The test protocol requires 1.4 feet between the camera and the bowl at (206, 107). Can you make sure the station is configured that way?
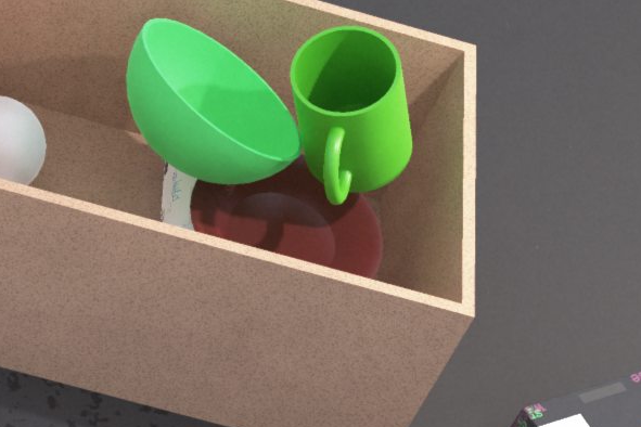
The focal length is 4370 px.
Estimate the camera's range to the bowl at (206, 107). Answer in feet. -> about 10.1 feet
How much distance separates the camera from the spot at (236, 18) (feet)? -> about 10.1 feet
